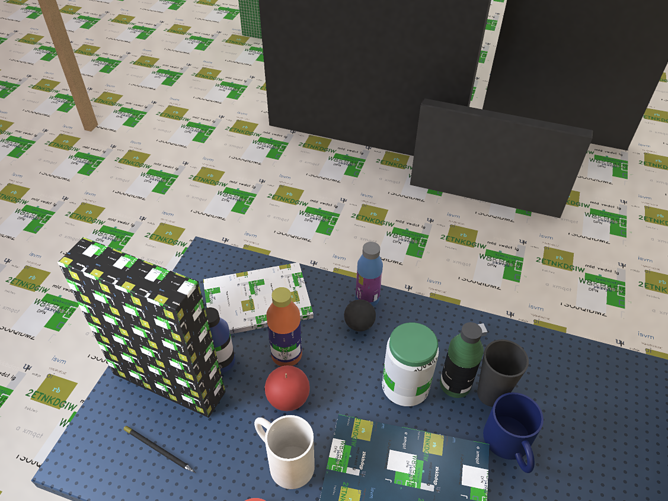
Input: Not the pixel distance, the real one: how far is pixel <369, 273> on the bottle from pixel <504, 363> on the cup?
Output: 268 millimetres
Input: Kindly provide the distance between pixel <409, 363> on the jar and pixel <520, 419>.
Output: 220 millimetres
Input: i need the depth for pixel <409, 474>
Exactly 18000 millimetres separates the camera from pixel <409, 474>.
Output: 18000 millimetres can't be right. It looks like about 904 millimetres.
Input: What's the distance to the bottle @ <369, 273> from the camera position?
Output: 1060 millimetres
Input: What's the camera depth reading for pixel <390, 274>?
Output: 2029 millimetres
